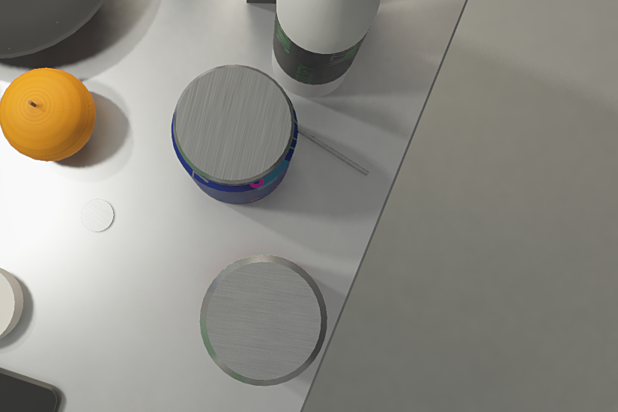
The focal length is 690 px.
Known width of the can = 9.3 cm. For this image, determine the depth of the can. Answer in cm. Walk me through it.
Physical size = 9.3 cm (given)
Edges: (217, 274), (309, 366)
Size in pixels = sqrt((309 - 217)^2 + (366 - 274)^2) = 130 px
Depth = focal length * physical size / size in pixels = 690 * 9.3 / 130 = 49.4 cm
